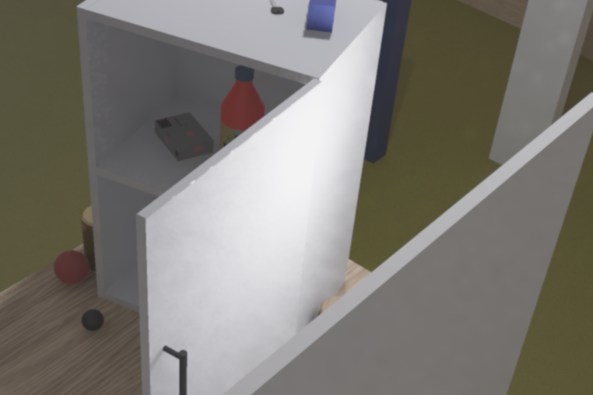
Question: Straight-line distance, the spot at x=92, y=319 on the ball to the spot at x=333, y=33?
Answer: That's roughly 0.68 m.

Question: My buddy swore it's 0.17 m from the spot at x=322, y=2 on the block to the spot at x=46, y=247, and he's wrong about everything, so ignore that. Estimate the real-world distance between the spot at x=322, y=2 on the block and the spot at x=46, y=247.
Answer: Around 2.01 m, point to point.

